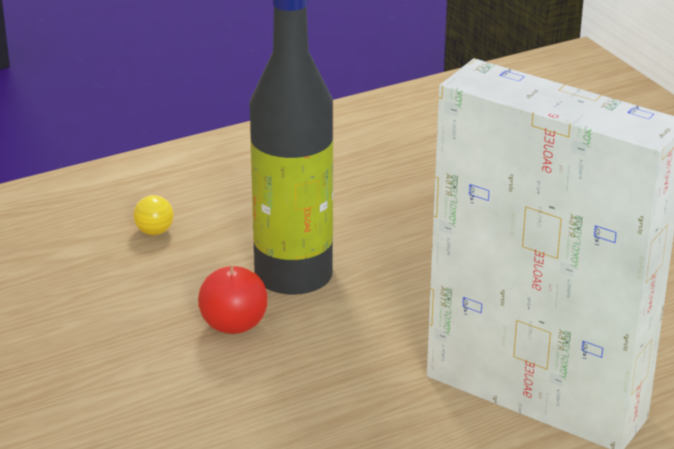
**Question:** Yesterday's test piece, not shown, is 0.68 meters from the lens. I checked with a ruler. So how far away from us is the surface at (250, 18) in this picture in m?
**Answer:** 3.59 meters

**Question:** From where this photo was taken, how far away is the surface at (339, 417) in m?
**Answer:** 1.38 meters

